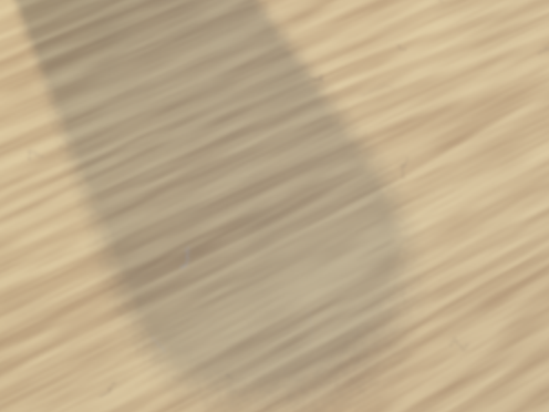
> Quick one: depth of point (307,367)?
30.5 cm.
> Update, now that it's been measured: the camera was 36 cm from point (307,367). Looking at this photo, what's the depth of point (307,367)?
36 cm.
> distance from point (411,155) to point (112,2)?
12.2 cm.
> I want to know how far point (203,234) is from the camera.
35.7 cm.
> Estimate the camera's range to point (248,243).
36.2 cm.
